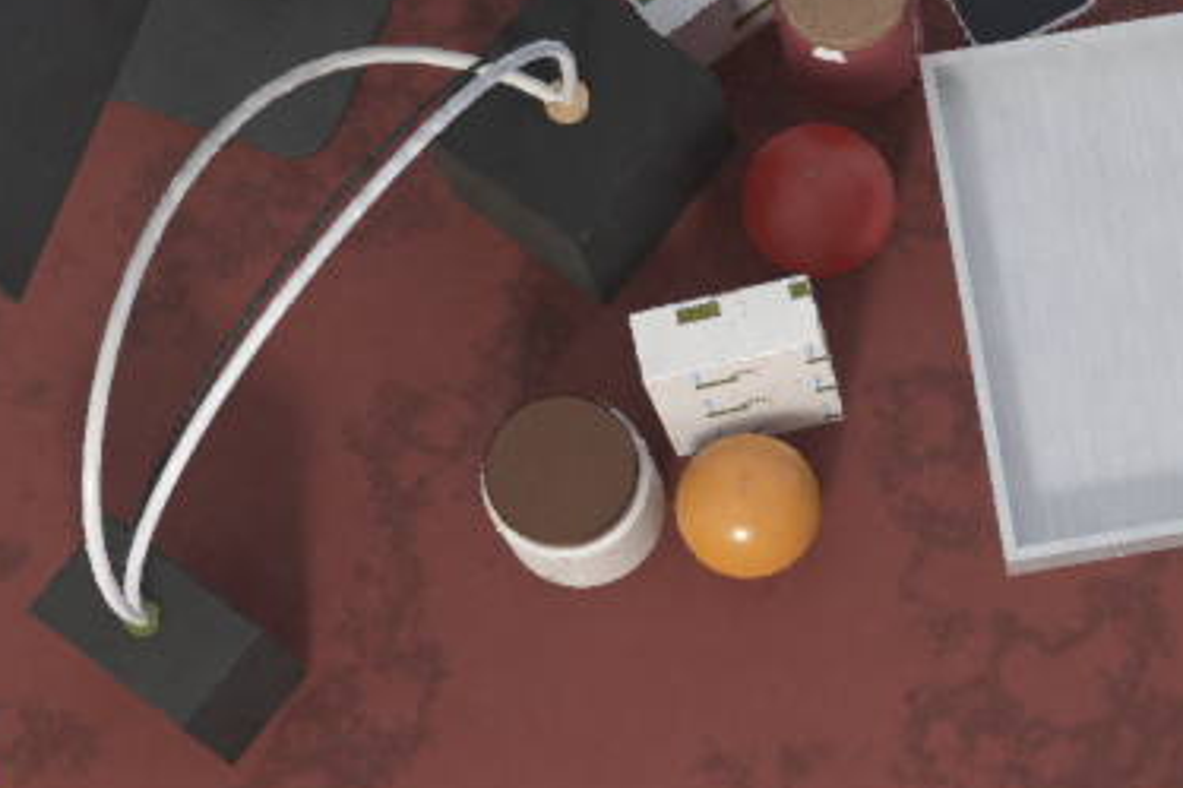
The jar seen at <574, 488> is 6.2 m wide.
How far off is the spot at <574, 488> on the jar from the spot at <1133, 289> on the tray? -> 0.34 m
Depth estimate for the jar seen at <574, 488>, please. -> 2.14 m
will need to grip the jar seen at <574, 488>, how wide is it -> 6.2 m can't be right. It looks like about 0.09 m.
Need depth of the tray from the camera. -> 2.26 m
